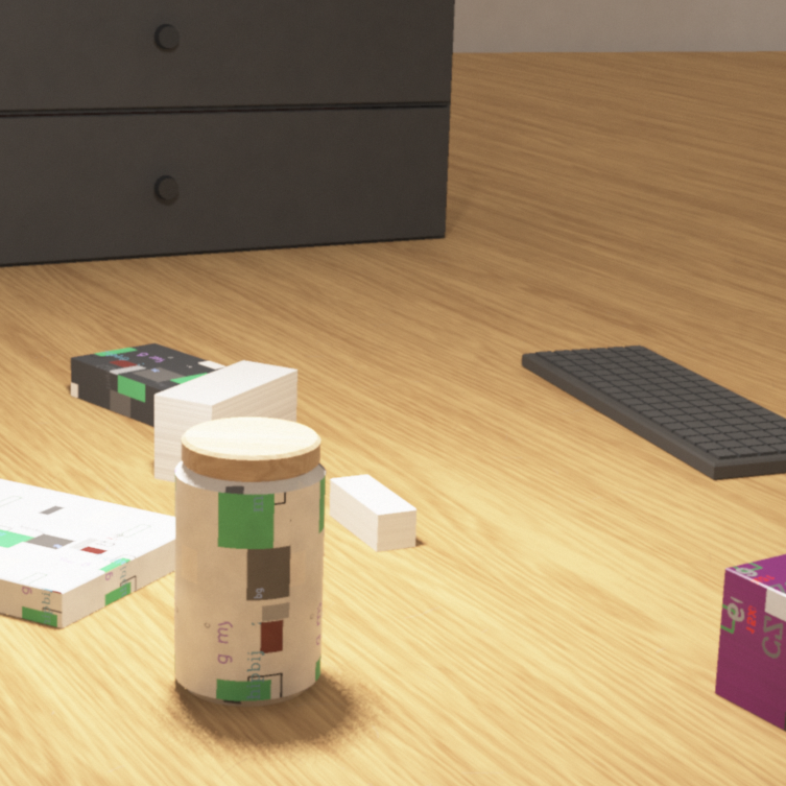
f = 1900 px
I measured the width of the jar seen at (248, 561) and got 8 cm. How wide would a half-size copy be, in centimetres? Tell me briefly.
Going by the figure you gave, it's 4 cm.
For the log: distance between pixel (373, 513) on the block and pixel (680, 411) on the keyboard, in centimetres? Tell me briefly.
40 cm
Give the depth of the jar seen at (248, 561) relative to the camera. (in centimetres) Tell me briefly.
Depth: 101.7 cm.
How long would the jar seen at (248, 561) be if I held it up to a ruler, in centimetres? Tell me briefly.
It's 15.8 cm long.
